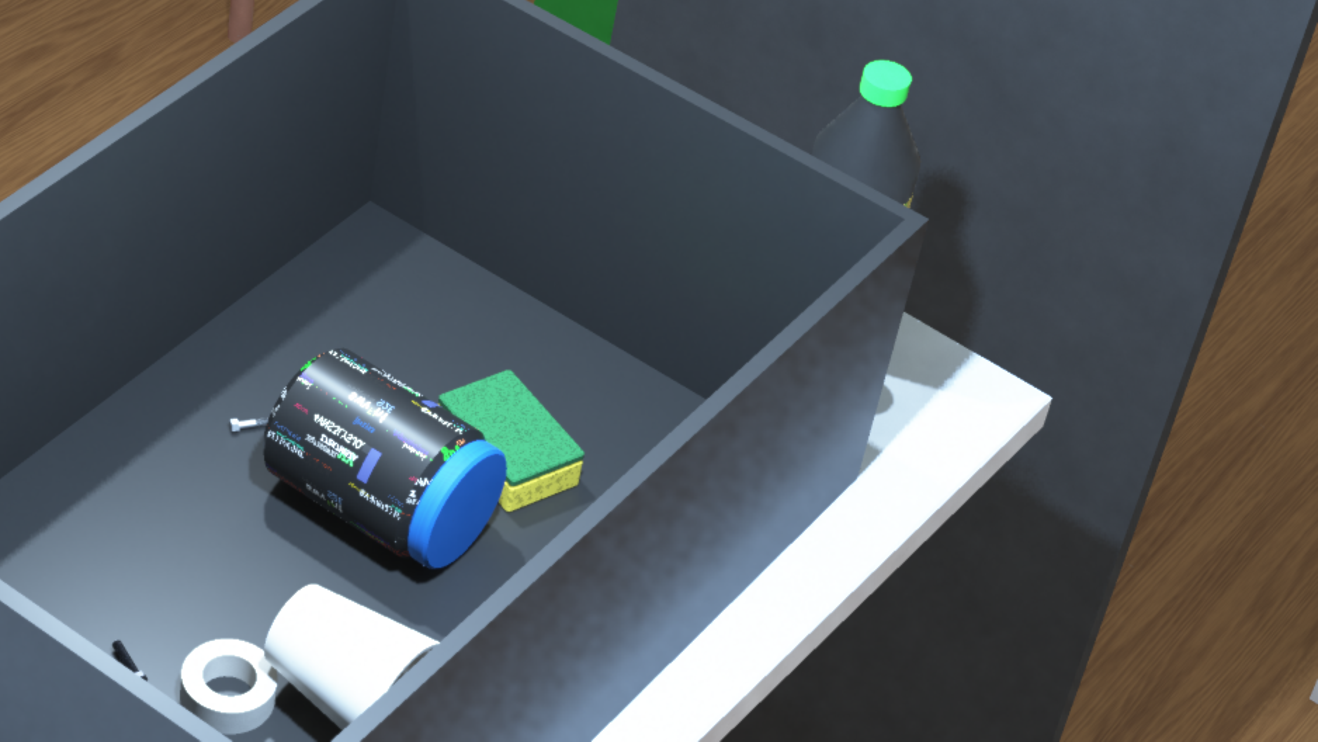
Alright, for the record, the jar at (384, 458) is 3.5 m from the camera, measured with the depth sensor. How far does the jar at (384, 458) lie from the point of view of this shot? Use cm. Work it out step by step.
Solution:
Depth ≈ 350.0 cm (from the question)
There's nothing to calculate: the depth is 350.0 cm.
